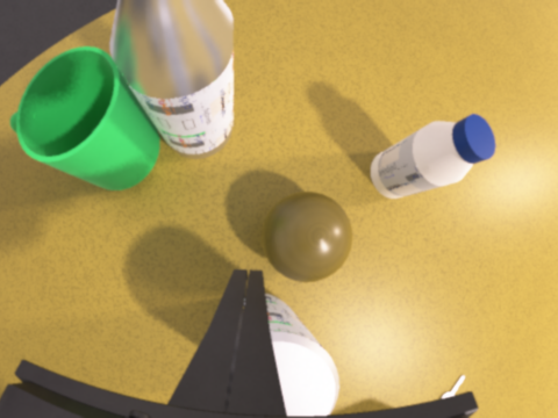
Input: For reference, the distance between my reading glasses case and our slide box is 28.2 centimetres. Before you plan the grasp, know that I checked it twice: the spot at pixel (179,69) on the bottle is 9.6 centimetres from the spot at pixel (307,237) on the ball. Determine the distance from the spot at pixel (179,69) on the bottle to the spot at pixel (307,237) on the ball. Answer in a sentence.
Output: No need to estimate: it's 9.6 centimetres.
